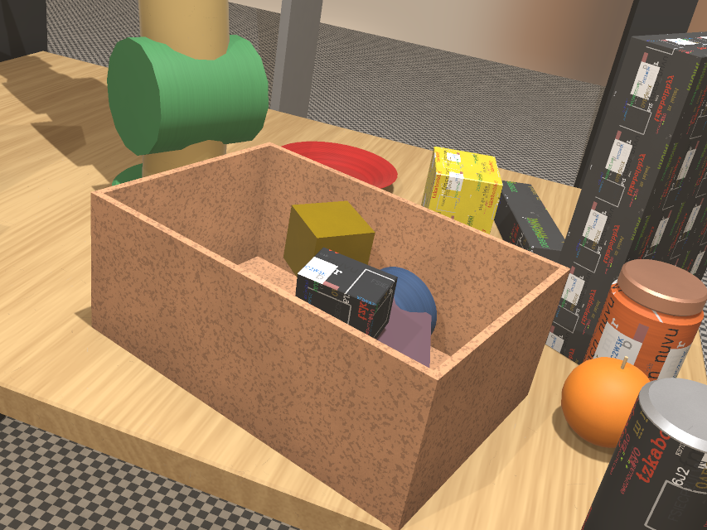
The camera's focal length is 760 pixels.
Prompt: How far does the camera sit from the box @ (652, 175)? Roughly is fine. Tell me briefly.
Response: 23 in or so.

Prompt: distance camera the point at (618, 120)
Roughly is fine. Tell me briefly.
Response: Roughly 24 in.

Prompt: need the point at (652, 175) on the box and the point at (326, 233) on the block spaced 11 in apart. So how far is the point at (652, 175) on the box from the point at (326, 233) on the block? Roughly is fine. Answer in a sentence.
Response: It's about 10 in.

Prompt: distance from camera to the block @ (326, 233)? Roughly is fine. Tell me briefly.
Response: 23 in, roughly.

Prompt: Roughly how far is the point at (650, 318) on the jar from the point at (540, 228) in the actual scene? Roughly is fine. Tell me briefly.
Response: About 11 in apart.

